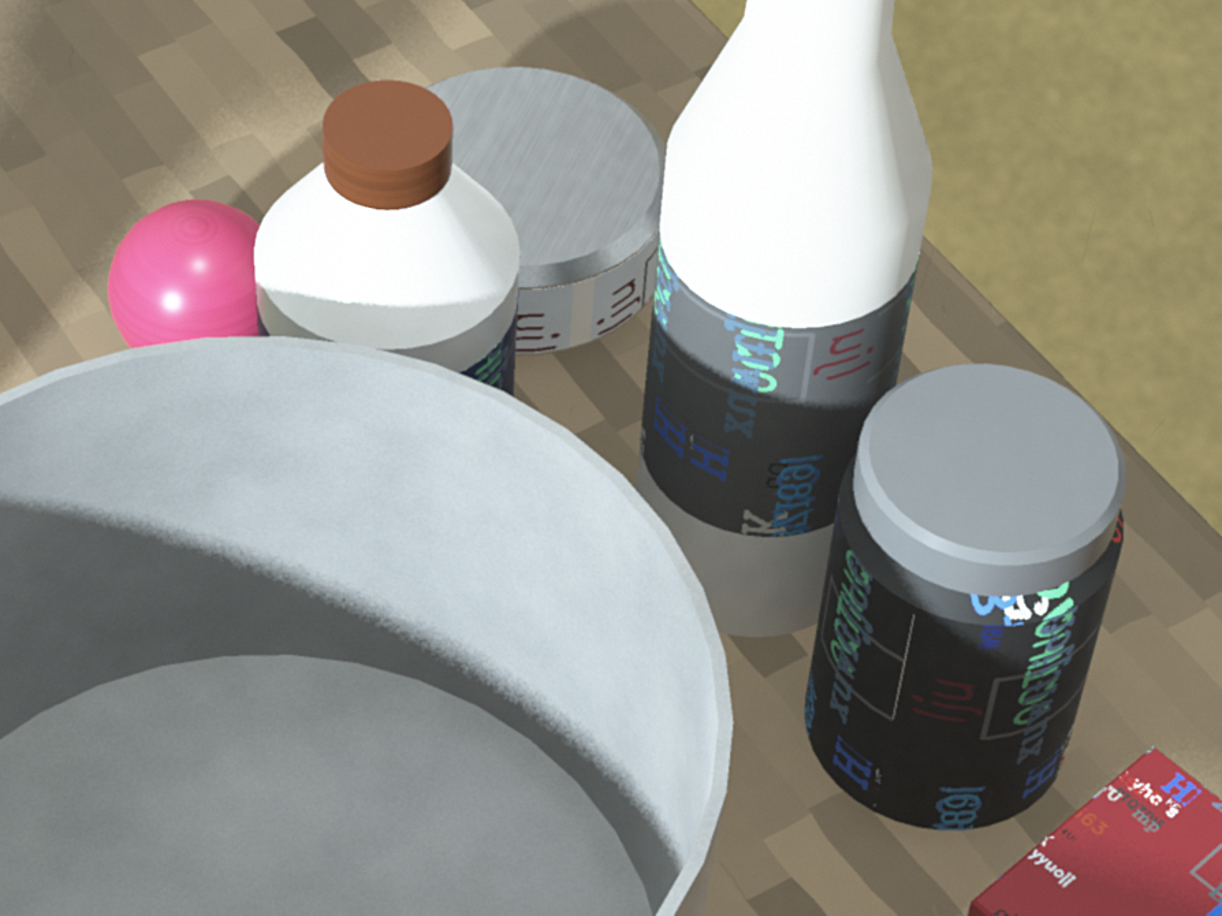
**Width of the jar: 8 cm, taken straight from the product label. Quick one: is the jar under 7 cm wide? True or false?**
False

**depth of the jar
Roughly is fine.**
92 cm

